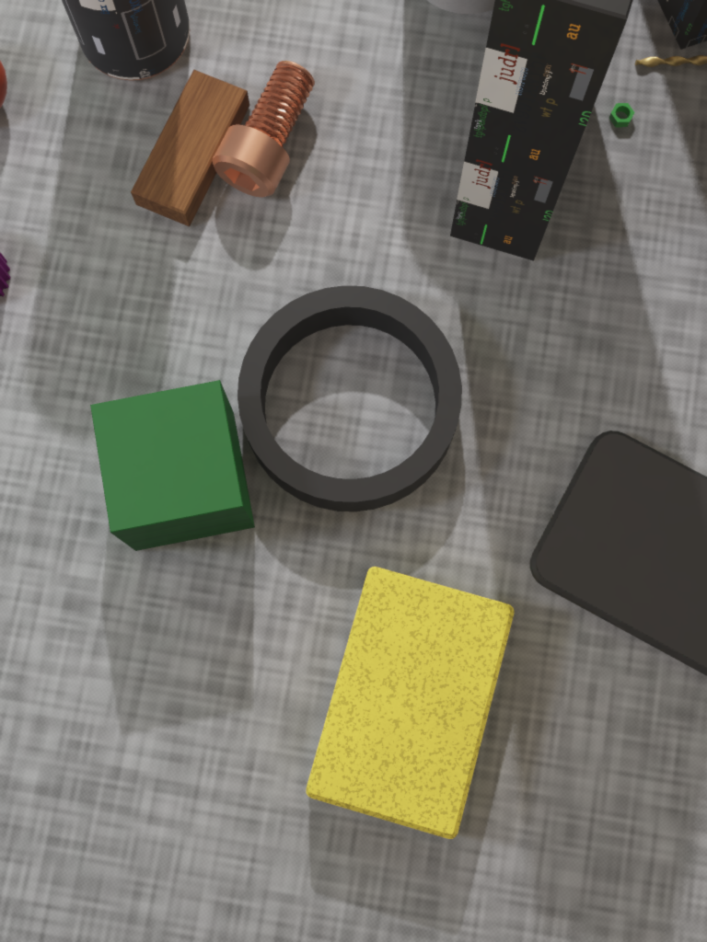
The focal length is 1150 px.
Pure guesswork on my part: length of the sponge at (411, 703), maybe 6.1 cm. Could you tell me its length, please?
9.5 cm
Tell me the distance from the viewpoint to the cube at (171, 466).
45.2 cm
